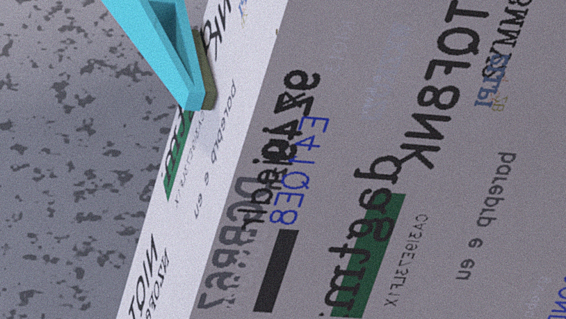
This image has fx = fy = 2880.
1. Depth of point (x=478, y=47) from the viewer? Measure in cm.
Approx. 49.7 cm
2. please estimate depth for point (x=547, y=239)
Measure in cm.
Approx. 53 cm
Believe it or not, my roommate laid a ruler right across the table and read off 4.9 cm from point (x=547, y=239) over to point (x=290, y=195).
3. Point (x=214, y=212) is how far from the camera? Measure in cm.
Approx. 48.9 cm
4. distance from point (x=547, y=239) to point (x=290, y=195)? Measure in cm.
4.9 cm
